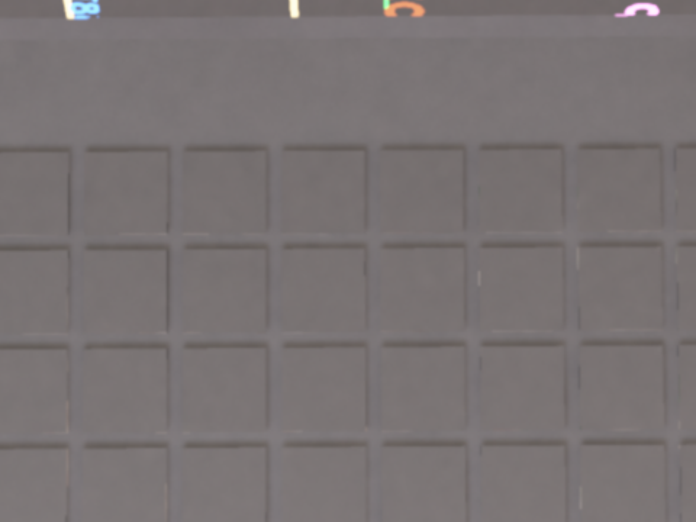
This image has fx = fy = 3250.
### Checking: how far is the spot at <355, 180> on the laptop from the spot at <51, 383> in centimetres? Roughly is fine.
Just about 7 centimetres.

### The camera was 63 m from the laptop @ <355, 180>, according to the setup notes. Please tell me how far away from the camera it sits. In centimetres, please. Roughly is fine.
That 63 m doesn't fit this picture. I'd estimate 63 centimetres.

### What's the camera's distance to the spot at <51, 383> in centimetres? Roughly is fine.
The camera is 62 centimetres from the spot at <51, 383>.

